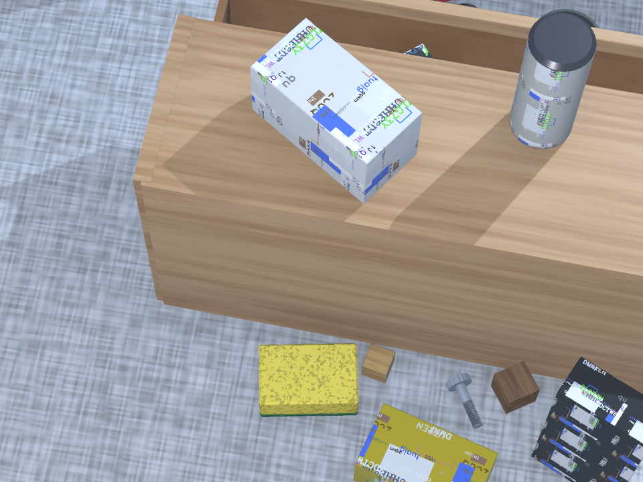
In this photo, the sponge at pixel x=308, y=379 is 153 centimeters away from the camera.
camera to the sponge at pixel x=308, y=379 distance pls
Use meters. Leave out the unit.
1.53
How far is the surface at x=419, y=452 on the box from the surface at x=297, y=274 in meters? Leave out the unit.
0.2
